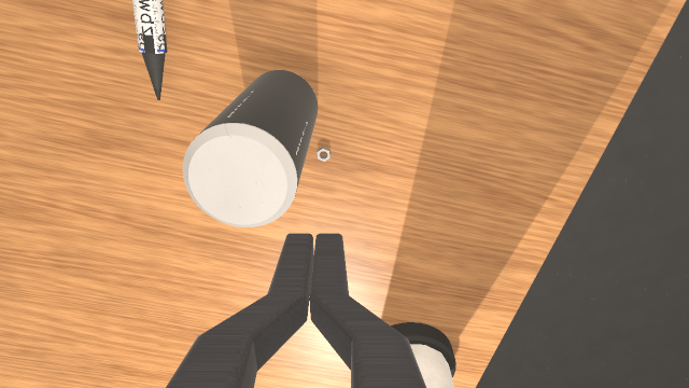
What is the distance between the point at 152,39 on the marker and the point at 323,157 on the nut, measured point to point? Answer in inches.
Approximately 5.6 inches.
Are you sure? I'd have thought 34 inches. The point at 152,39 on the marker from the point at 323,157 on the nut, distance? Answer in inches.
Approximately 5.6 inches.
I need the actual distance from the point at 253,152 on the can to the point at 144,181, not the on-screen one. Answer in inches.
Approximately 7.9 inches.
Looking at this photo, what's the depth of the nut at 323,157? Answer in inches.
Approximately 12.6 inches.
